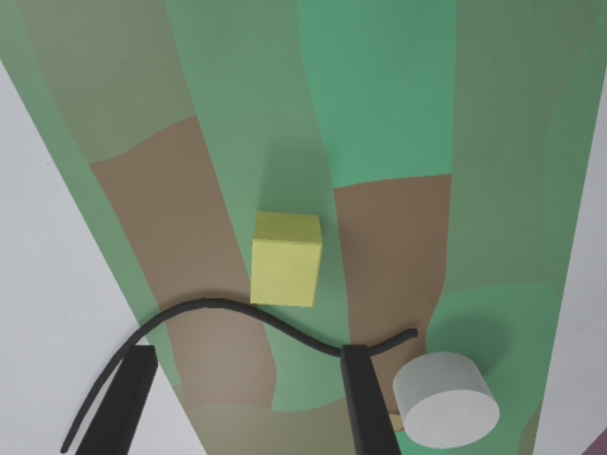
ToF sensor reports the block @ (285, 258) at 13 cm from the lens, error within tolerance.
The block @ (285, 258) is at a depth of 13 cm.
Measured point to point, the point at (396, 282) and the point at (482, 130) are 6.9 cm apart.
